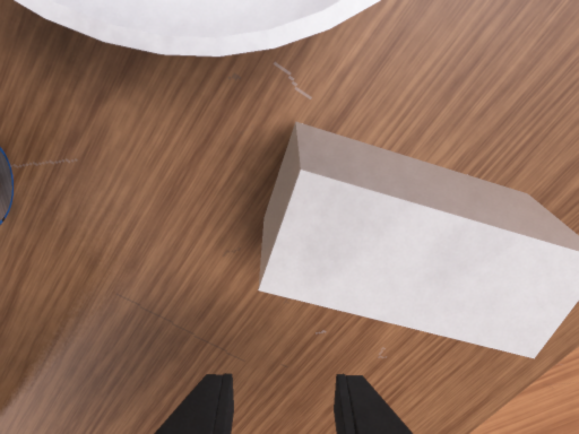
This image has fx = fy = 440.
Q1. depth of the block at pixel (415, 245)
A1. Depth: 98 millimetres.

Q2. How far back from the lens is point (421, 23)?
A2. Looks like 112 millimetres.

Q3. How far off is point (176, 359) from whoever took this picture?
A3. Close to 163 millimetres.

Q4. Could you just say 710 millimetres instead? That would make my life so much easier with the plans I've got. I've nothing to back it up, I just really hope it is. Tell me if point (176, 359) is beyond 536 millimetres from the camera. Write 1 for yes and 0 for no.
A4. 0

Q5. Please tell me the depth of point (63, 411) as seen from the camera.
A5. 175 millimetres from the camera.

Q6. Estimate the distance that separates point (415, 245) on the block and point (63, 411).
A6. It's about 157 millimetres.

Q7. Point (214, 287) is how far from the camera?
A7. Roughly 148 millimetres from the viewpoint.

